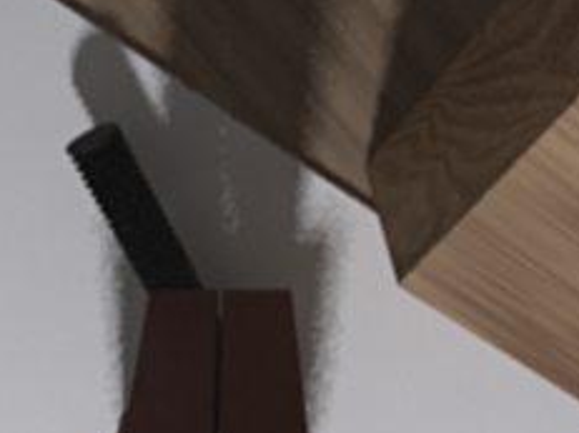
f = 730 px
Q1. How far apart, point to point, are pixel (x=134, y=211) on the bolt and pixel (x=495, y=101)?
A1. 0.069 meters

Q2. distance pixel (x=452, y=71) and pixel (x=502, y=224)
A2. 0.045 meters

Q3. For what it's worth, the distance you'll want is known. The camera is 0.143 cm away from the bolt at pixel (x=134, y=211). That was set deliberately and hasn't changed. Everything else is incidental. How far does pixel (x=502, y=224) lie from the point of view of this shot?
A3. 0.112 meters

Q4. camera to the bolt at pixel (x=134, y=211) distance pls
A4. That 0.143 cm doesn't fit this picture. I'd estimate 0.143 meters.

